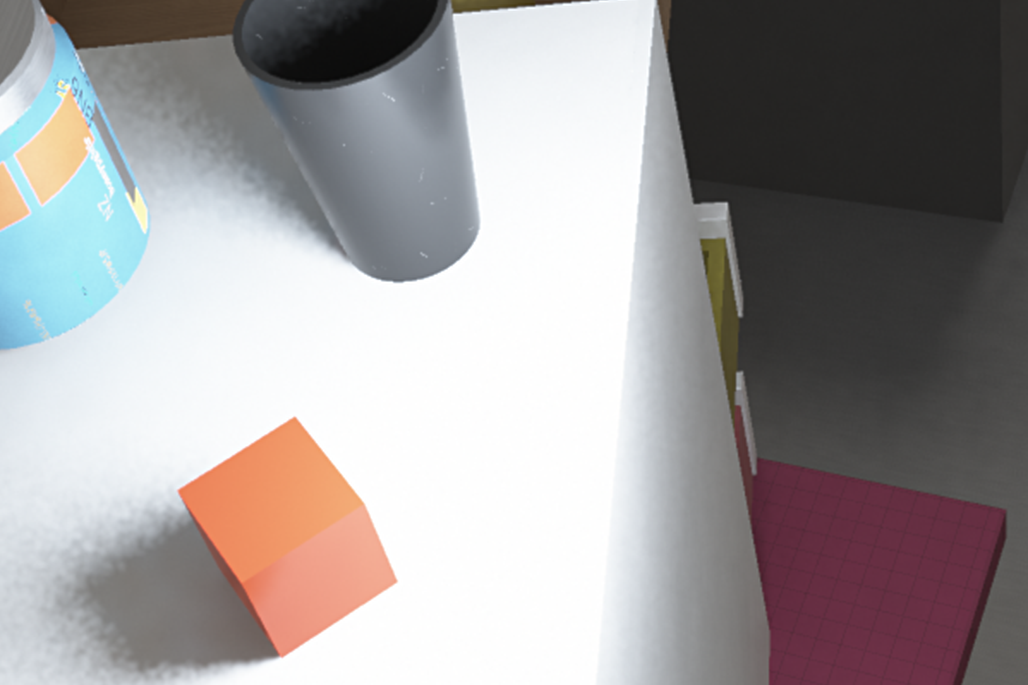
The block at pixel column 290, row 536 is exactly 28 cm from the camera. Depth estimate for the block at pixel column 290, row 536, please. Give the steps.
Distance from the camera = 28.0 cm (your figure)
Answer: 28.0 cm
